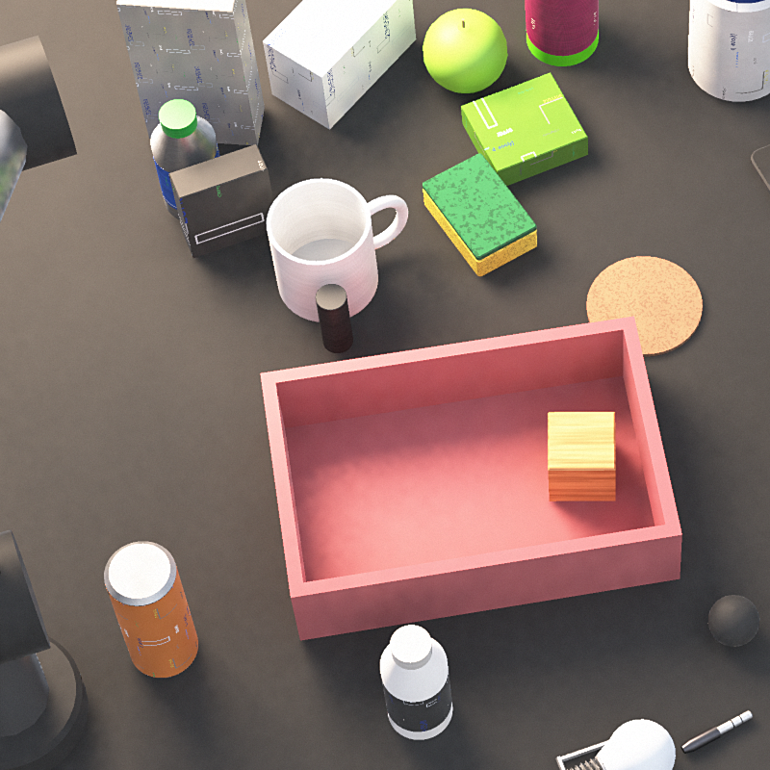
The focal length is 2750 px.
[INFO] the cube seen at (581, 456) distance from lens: 2.15m
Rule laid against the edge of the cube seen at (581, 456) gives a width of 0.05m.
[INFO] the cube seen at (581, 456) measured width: 0.05m
